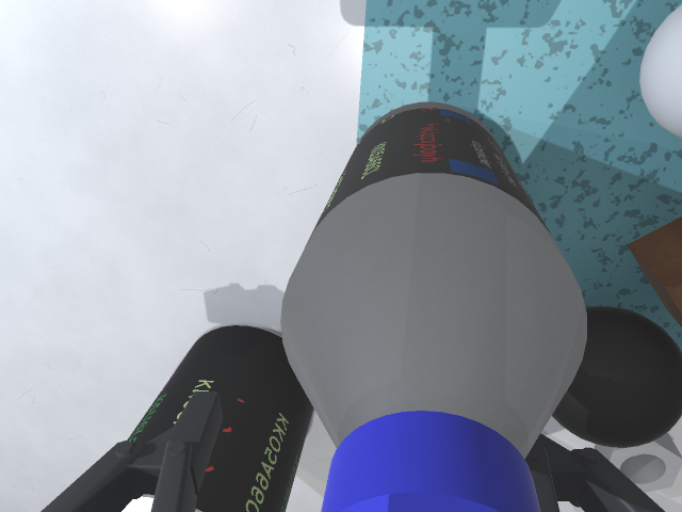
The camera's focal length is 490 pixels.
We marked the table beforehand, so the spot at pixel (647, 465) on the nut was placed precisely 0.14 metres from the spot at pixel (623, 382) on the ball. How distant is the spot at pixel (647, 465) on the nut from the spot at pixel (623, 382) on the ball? I get 0.14 metres.
